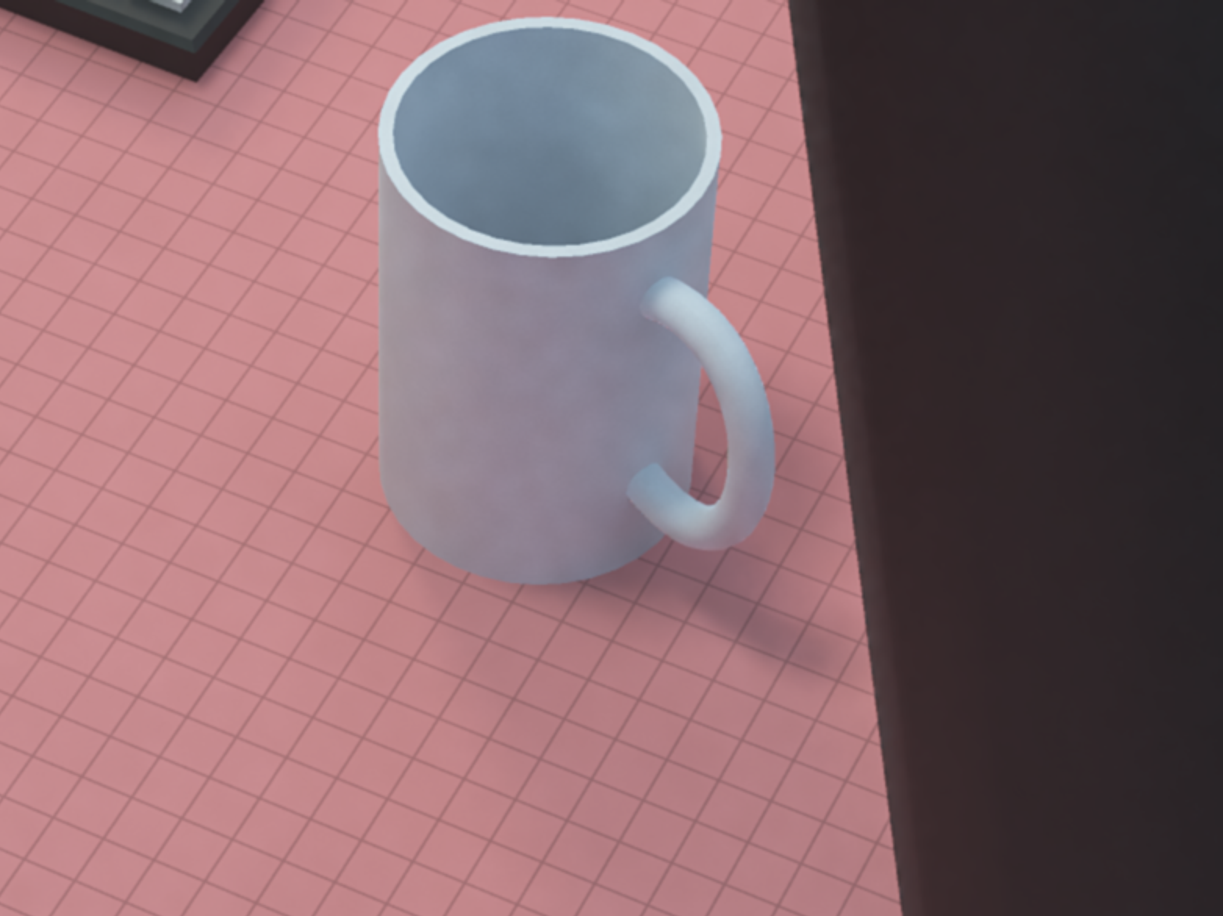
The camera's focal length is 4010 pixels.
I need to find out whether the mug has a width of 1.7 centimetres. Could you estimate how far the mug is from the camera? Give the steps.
Actual size ≈ 7.4 cm
Opposite edges: (379, 329), (708, 271)
Apparent size = √((708 − 379)² + (329 − 271)²) = 334 px
Distance from the camera = focal length × actual size ÷ apparent size = 4010 × 7.4 ÷ 334 = 88.8 cm
